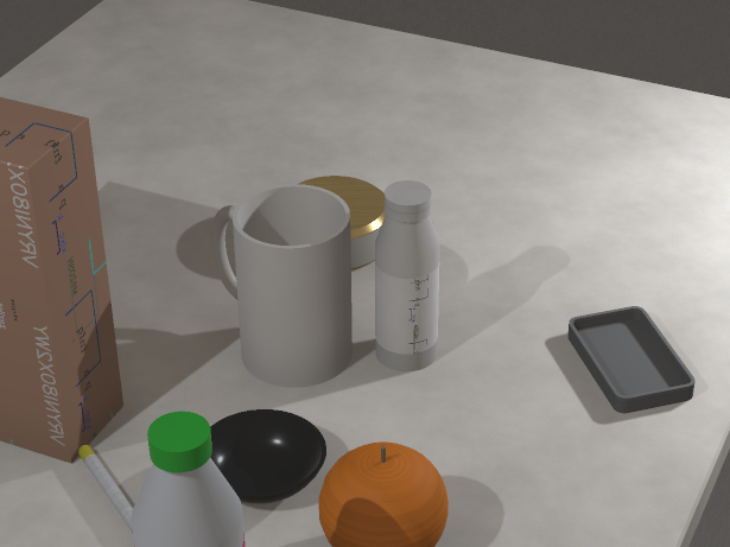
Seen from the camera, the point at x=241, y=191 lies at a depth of 1292mm.
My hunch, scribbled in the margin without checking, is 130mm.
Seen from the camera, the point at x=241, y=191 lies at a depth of 1292mm.
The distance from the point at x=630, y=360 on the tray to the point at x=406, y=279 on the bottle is 169mm.
